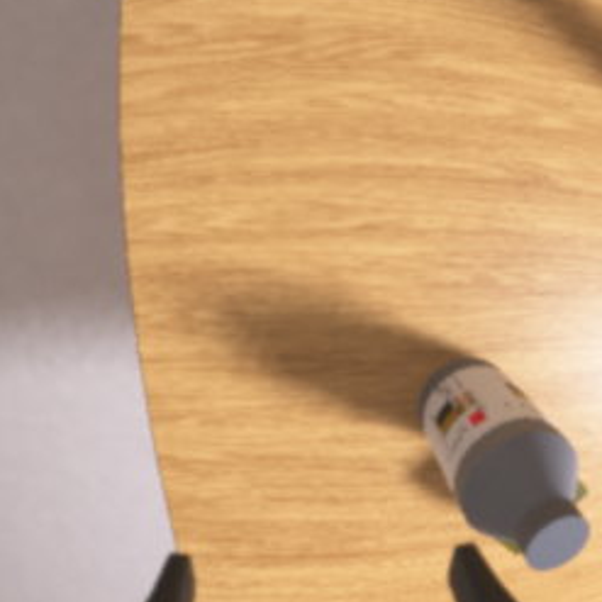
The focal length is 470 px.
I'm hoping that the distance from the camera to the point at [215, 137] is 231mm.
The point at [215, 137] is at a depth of 238mm.
